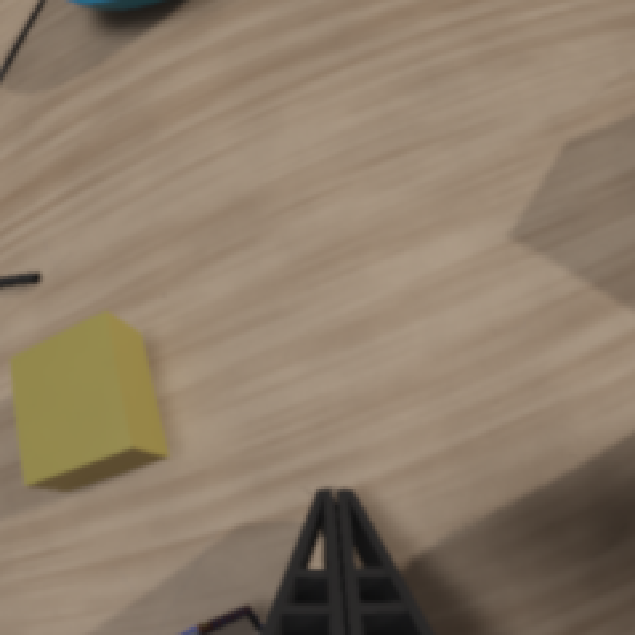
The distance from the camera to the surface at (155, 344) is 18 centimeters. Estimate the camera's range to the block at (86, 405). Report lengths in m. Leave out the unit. 0.151
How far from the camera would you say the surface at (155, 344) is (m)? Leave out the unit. 0.18
